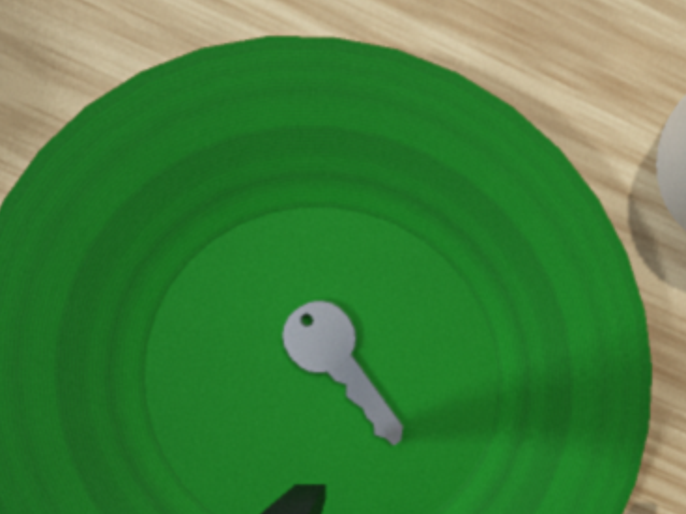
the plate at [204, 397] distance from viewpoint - 0.172 meters
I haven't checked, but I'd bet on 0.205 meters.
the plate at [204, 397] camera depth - 0.172 meters
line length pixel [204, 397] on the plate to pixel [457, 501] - 0.082 meters
